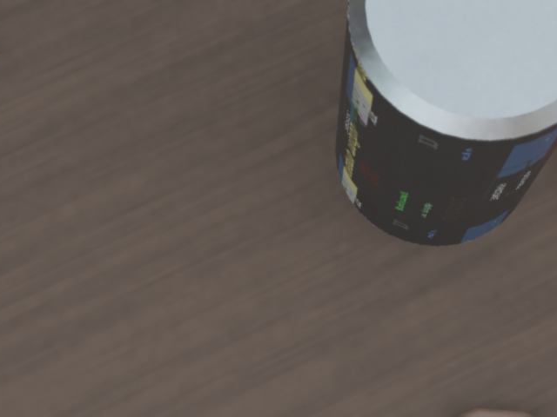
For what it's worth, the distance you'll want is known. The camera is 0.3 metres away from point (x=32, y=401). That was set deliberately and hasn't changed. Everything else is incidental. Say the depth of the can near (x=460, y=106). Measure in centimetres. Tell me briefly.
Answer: 21.9 centimetres.
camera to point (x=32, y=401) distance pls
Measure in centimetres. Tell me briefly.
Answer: Based on your figure, 30 centimetres.
